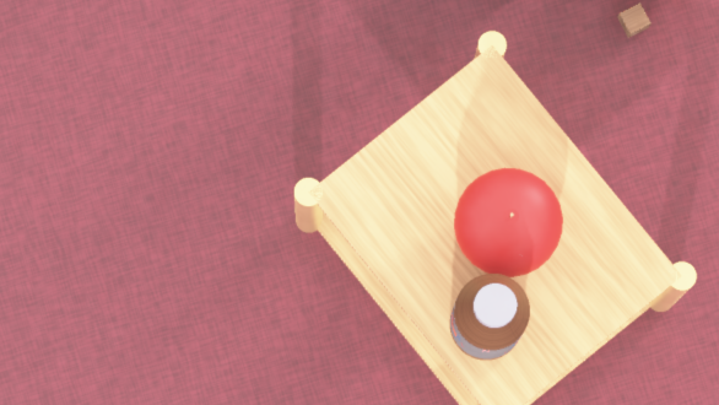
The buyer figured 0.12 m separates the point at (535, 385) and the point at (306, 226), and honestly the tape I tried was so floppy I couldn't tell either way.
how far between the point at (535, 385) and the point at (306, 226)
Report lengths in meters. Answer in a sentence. As the crow flies, the point at (535, 385) to the point at (306, 226) is 0.25 m.
